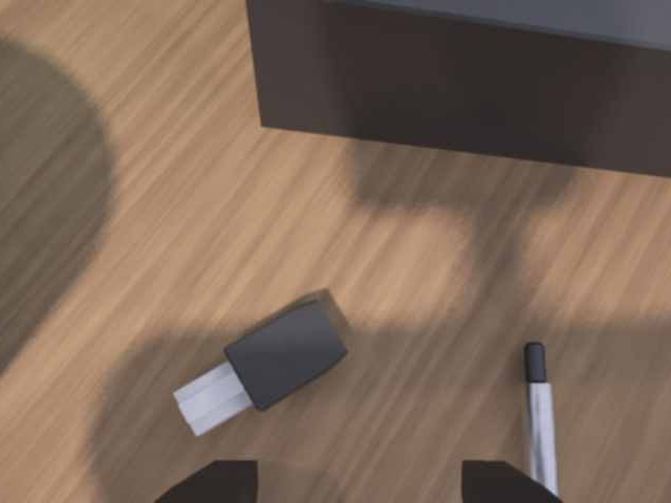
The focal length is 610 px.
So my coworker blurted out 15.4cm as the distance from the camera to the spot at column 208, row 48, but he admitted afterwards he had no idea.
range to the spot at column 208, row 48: 18.5cm
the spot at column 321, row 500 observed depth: 15.3cm
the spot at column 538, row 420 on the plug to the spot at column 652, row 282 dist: 5.7cm
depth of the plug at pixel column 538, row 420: 15.3cm
